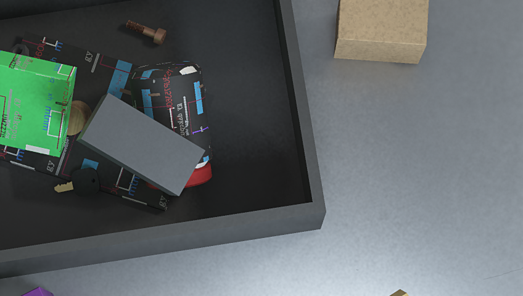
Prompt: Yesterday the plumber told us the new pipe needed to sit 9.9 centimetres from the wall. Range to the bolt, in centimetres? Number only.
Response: 130

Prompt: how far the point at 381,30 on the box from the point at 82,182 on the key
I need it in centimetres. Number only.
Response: 31

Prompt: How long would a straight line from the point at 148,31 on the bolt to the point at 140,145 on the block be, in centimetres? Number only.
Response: 19

